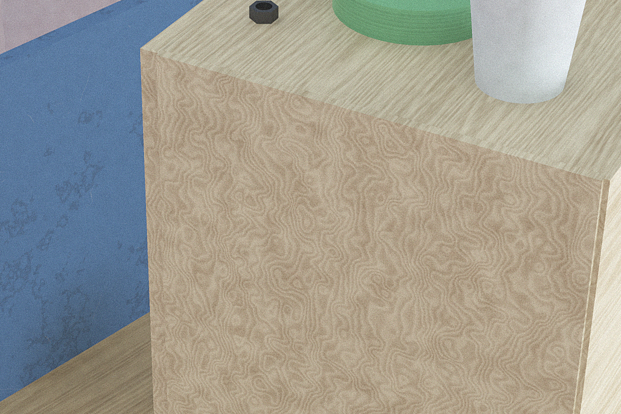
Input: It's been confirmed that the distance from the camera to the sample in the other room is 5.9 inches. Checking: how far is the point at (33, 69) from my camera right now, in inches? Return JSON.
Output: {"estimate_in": 66.2}
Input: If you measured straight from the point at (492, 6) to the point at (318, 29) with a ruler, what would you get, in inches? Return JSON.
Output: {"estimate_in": 5.7}
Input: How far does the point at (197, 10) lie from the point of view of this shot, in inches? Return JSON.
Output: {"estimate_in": 45.5}
